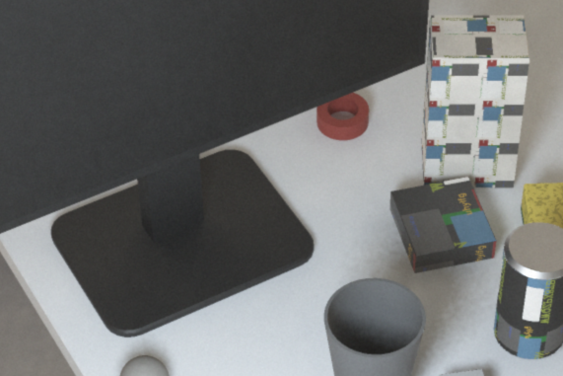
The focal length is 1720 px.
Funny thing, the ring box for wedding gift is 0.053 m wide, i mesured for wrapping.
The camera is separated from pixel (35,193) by 1.52 m.
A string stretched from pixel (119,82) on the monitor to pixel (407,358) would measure 0.34 m.
